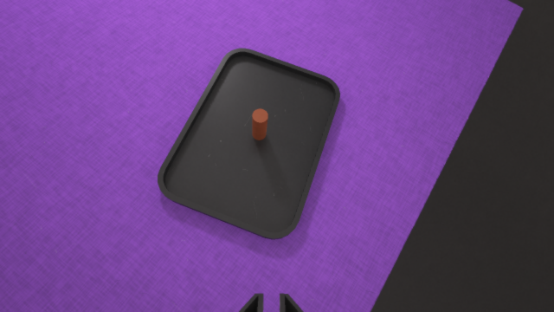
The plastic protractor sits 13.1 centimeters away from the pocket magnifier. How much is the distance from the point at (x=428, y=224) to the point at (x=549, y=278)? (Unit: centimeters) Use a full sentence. Going straight from the point at (x=428, y=224) to the point at (x=549, y=278) covers 49.3 centimeters.
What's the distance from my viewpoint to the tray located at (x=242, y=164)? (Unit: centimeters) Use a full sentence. The distance from the camera to the tray located at (x=242, y=164) is 39.3 centimeters.
